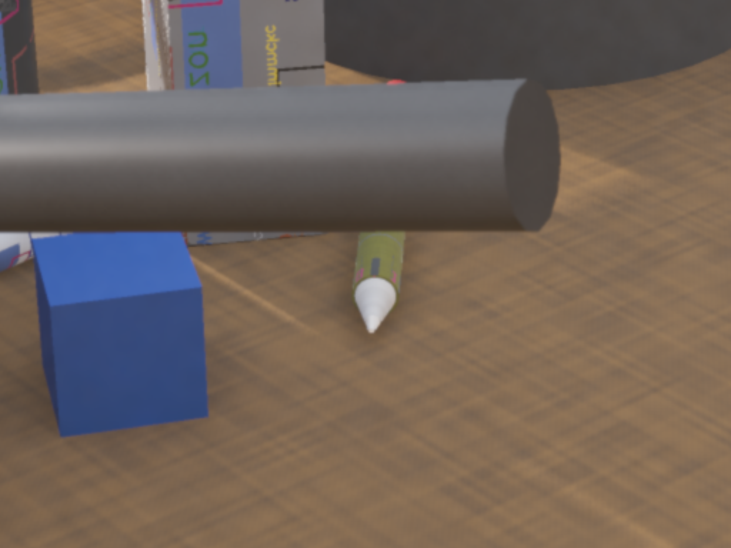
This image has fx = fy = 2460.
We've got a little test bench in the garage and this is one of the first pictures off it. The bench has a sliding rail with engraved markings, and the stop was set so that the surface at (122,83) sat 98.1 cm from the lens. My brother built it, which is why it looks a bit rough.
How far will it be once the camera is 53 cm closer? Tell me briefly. That would be 45.1 cm.
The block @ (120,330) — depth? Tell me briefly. 73.2 cm.
